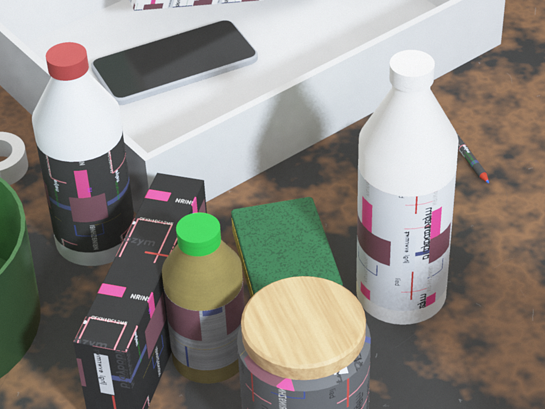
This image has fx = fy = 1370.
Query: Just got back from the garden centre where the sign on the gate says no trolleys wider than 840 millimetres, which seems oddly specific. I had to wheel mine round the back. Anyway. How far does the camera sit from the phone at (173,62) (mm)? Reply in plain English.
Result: The phone at (173,62) is at a depth of 1276 millimetres.
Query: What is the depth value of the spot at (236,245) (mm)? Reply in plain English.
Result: The depth of the spot at (236,245) is 1104 millimetres.
